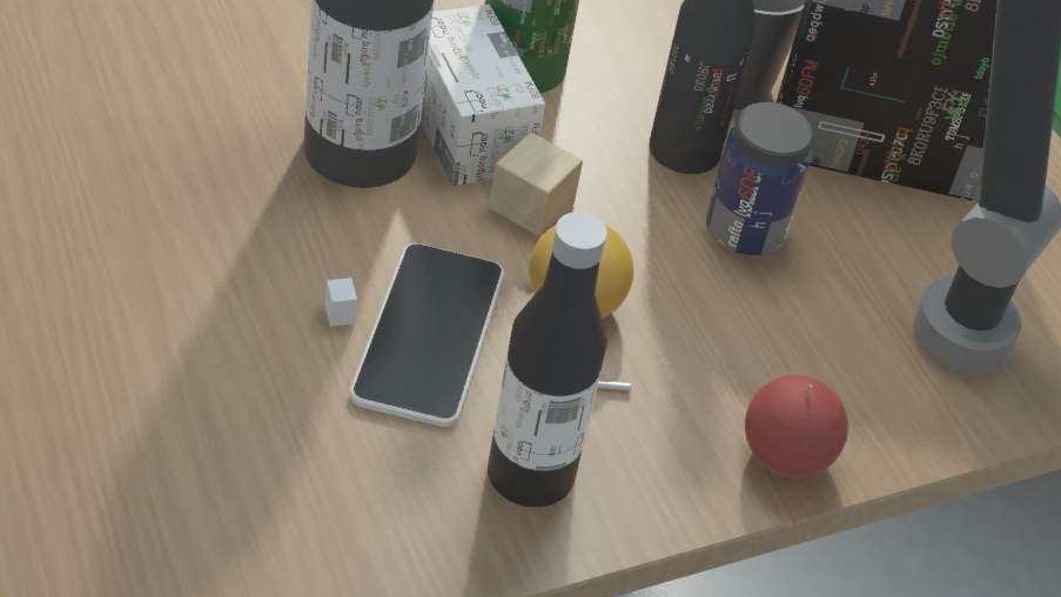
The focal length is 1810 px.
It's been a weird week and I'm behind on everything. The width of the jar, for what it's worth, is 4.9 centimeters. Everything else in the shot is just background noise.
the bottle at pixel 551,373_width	4.6 centimeters.
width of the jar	4.9 centimeters.
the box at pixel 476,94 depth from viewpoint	106.8 centimeters.
